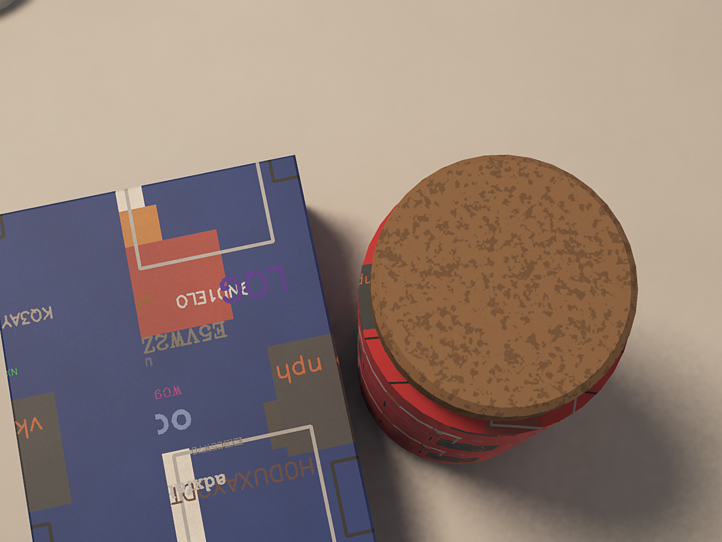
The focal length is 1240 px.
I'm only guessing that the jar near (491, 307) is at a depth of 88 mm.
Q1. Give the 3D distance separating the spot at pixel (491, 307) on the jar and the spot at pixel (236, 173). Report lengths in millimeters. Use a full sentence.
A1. The vector from the spot at pixel (491, 307) on the jar to the spot at pixel (236, 173) has a length of 130 mm.

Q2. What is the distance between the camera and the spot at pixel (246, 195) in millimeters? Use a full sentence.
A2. The scene depth at the spot at pixel (246, 195) is 393 mm.

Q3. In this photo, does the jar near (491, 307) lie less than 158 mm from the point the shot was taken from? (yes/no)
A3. no

